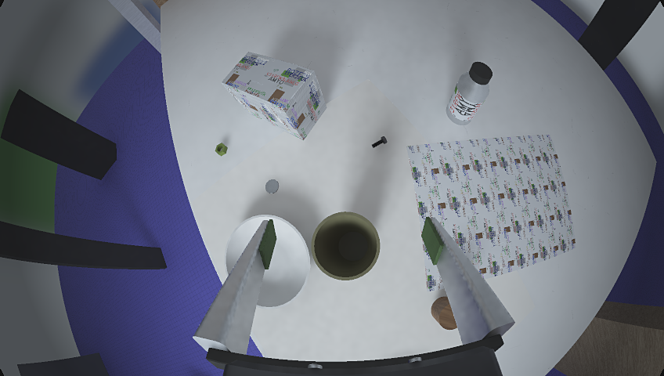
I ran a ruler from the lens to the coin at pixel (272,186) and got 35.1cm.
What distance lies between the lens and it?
35.1cm
